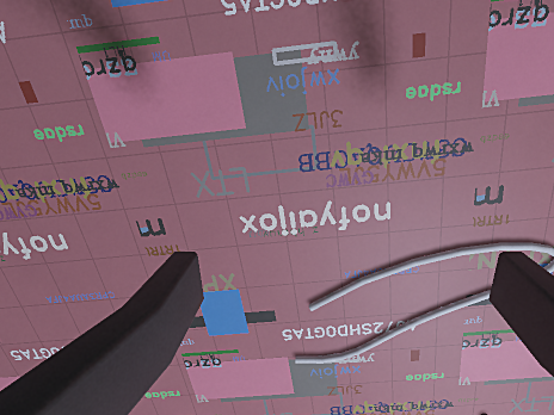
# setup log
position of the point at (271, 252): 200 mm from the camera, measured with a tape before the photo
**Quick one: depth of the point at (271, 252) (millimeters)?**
200 mm

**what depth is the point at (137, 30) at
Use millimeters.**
165 mm

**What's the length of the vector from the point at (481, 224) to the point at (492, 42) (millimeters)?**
92 mm

